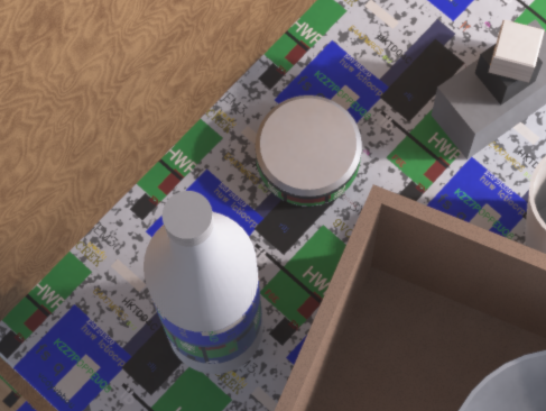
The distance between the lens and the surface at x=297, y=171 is 1178 mm.
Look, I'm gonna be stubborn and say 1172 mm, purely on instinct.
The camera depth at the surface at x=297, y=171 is 1178 mm.
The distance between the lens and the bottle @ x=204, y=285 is 962 mm.
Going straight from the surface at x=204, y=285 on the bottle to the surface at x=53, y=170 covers 159 mm.
